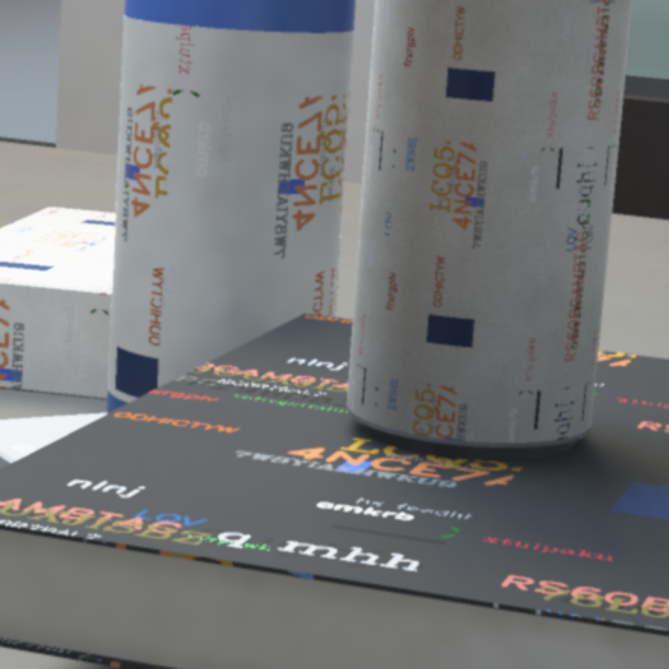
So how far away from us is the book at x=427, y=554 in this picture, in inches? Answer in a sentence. The book at x=427, y=554 has a depth from the camera of 16.1 inches.
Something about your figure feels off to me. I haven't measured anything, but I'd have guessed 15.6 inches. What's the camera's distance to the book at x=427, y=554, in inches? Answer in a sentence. The book at x=427, y=554 has a depth from the camera of 16.1 inches.
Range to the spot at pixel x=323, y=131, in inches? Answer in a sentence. In camera coordinates, the spot at pixel x=323, y=131 has a depth of 25.3 inches.
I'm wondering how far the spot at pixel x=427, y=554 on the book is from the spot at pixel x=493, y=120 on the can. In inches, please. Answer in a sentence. The 3D distance between the spot at pixel x=493, y=120 on the can and the spot at pixel x=427, y=554 on the book comes to 3.9 inches.
